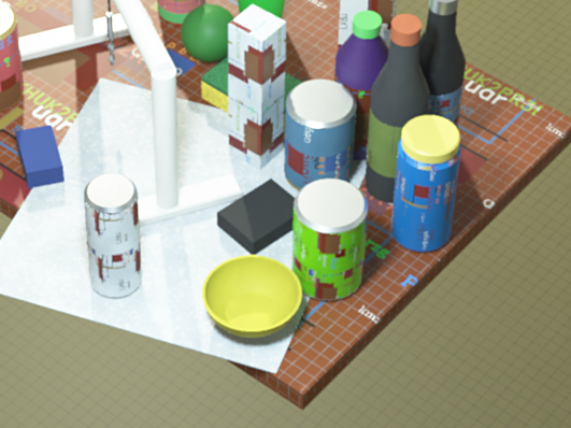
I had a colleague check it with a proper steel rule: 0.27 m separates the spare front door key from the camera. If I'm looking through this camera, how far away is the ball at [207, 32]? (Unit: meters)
Around 2.14 m.
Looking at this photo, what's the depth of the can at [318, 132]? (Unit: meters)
That's 1.97 m.
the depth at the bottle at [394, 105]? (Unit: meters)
Around 1.94 m.
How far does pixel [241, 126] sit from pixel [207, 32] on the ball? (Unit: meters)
Just about 0.15 m.
